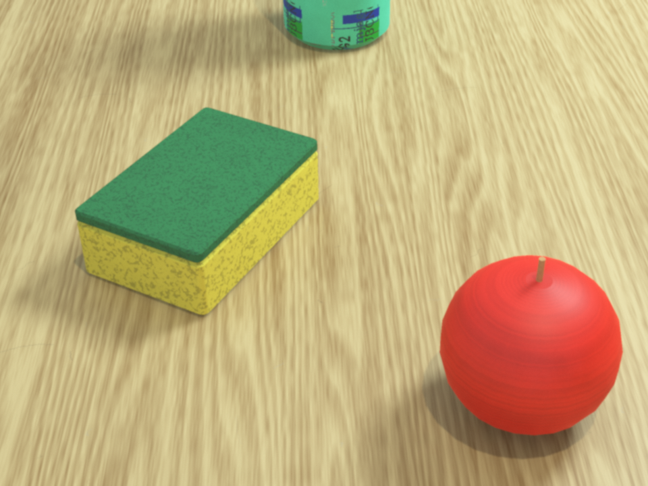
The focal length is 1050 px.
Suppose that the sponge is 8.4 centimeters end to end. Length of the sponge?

8.4 centimeters.

